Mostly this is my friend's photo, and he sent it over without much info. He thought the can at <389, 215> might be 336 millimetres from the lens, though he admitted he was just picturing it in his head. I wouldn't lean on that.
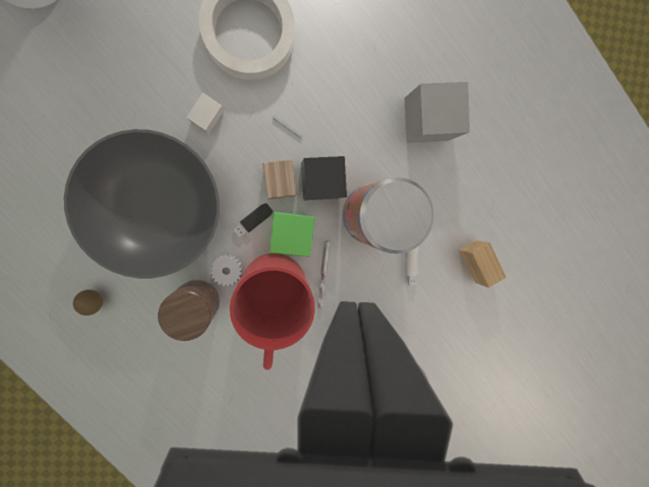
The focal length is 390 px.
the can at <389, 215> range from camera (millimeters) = 370
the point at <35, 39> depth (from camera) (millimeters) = 419
